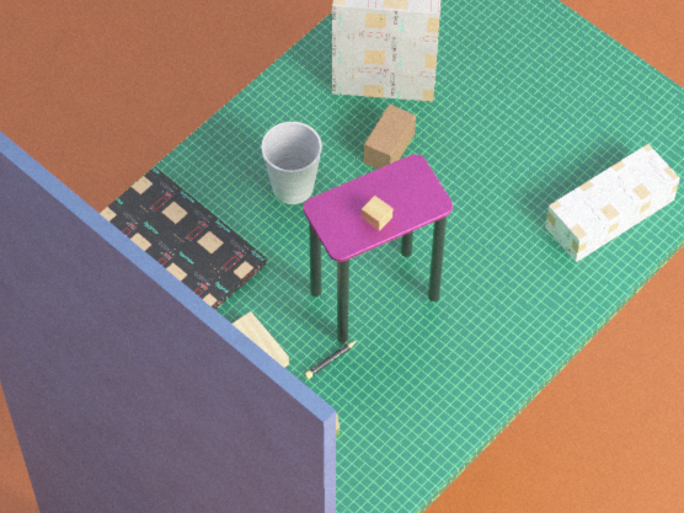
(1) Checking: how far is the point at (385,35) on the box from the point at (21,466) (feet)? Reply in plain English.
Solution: Taking depth into account, the point at (385,35) on the box and the point at (21,466) are 3.8 feet apart.
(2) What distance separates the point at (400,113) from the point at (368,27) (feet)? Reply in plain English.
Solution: The direct distance between the point at (400,113) and the point at (368,27) works out to 0.5 feet.
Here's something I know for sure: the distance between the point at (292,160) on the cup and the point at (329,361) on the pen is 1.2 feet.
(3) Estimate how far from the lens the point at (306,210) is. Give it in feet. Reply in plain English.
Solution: The point at (306,210) sits 10.2 feet from the camera.
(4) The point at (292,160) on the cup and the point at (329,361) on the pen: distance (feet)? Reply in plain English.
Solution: The 3D distance between the point at (292,160) on the cup and the point at (329,361) on the pen comes to 1.2 feet.
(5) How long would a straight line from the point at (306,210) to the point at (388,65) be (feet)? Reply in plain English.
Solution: Going straight from the point at (306,210) to the point at (388,65) covers 1.5 feet.
